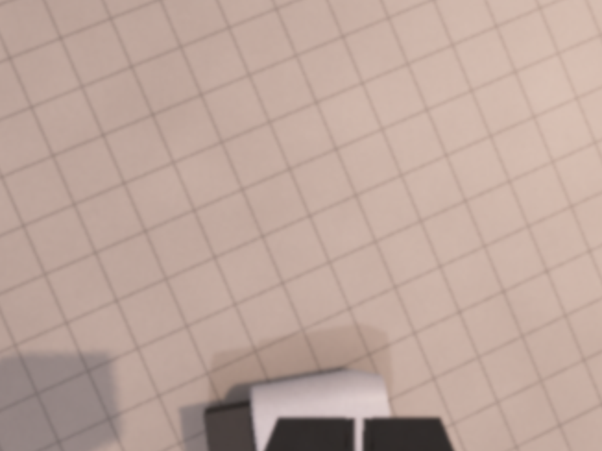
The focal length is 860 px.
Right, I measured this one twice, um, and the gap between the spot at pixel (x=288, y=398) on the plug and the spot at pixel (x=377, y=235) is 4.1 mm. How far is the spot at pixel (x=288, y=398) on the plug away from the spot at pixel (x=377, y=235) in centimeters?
4.1 mm can't be right. It looks like about 4.1 cm.

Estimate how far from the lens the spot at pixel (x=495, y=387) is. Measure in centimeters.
The depth is 20.5 cm.

